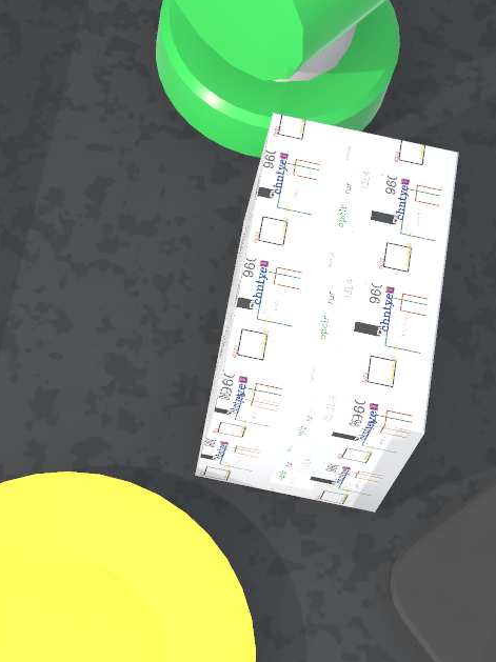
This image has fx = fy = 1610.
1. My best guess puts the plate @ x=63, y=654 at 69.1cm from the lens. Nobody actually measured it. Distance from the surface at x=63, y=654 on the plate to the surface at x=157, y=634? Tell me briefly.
That's roughly 4cm.
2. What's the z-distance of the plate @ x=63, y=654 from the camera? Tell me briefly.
About 67.2cm from the camera.
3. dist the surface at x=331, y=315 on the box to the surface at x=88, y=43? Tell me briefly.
approx 23.8cm
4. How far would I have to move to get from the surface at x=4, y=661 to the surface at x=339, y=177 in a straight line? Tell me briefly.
Estimated: 24.4cm.
